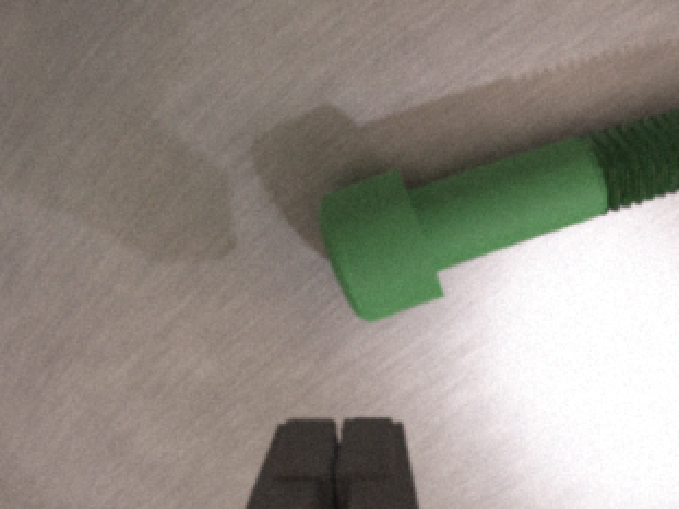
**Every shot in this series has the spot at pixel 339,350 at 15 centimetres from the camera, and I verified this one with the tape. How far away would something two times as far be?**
30 centimetres

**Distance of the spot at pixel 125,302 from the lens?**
14.8 centimetres

